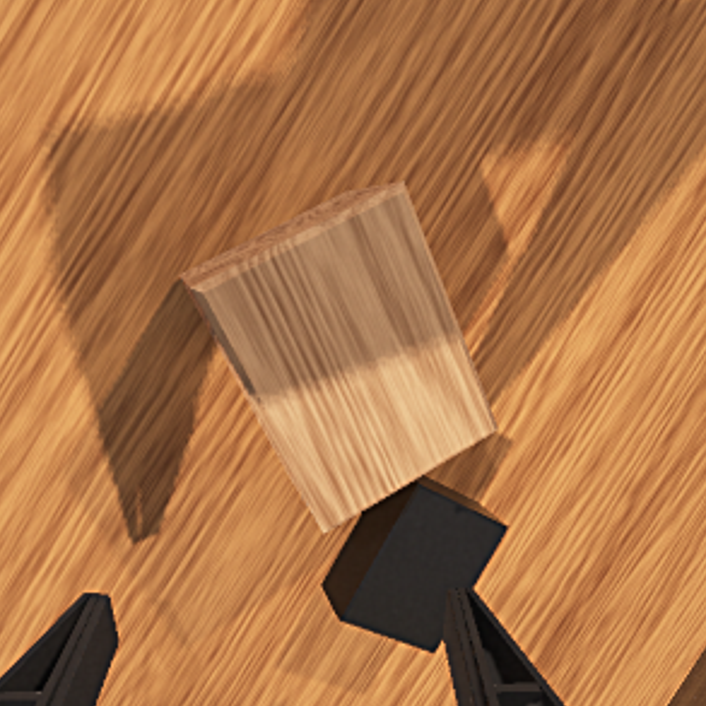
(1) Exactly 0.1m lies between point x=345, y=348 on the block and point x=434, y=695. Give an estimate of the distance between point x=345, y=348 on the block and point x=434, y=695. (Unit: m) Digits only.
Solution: 0.1
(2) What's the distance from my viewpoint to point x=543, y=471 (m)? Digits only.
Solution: 0.14
